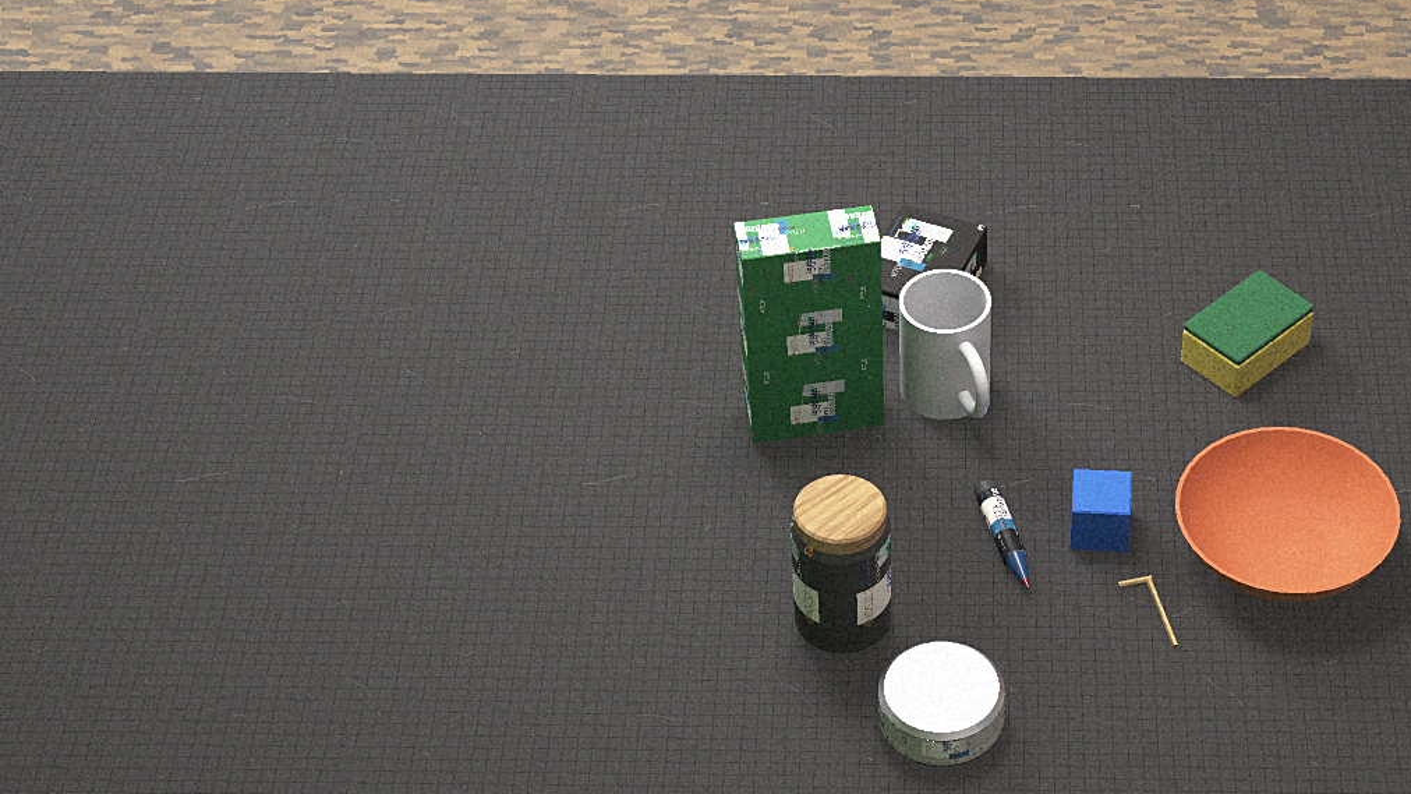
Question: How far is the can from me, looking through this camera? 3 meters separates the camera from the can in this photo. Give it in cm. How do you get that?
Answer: Distance ≈ 300.0 cm (given)
Answer: 300.0 cm
